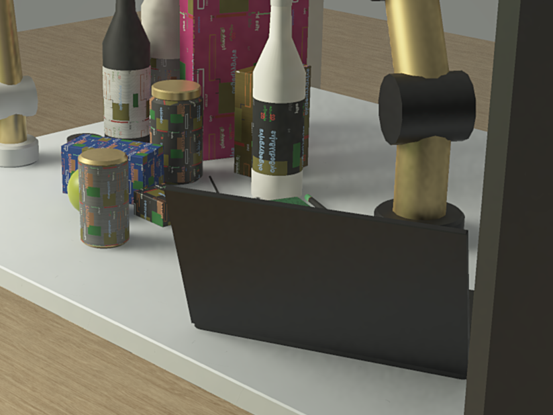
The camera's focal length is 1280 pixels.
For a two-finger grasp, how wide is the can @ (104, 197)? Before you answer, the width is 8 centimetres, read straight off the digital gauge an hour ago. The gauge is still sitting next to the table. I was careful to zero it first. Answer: 8 centimetres
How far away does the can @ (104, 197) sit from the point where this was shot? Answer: 208 centimetres
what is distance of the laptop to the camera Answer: 167 centimetres
